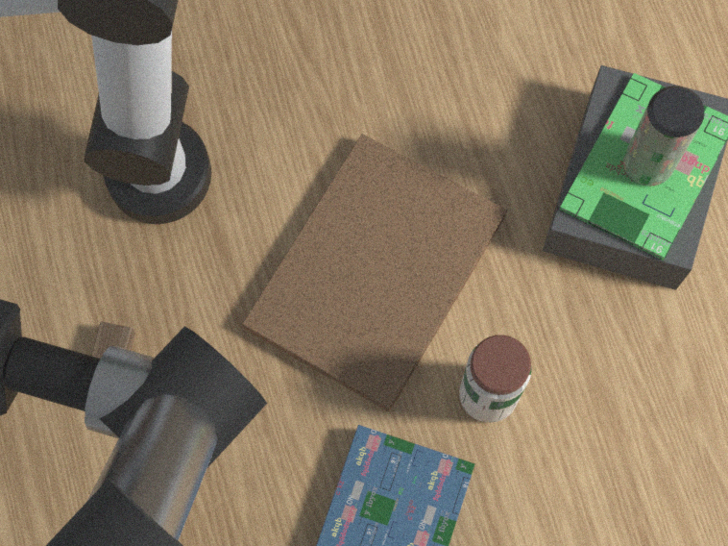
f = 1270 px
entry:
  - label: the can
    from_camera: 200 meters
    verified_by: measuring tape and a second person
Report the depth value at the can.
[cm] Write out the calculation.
200 meters can't be right, so I'll go by the picture.
Physical span ≈ 5.2 cm
Edges: (639, 124), (687, 148)
Apparent span = √((687 - 639)² + (148 - 124)²) = 54 px
Depth = focal length × physical span / apparent span = 1270 × 5.2 / 54 = 122.3 cm
